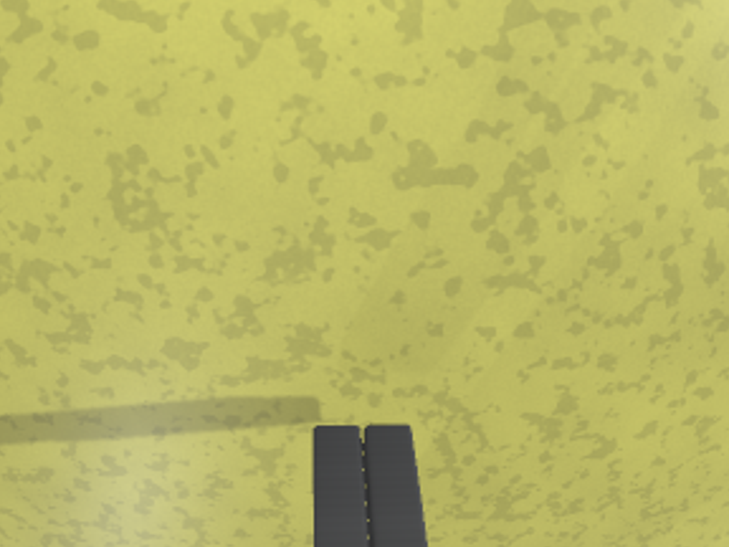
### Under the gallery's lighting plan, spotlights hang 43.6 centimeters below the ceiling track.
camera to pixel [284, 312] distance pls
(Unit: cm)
11.3

